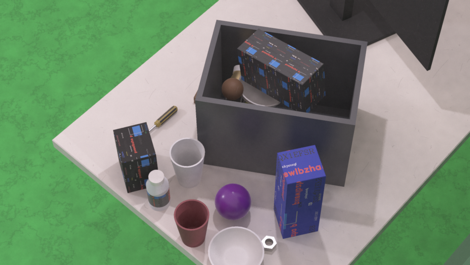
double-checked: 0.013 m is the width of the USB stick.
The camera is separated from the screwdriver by 2.01 m.
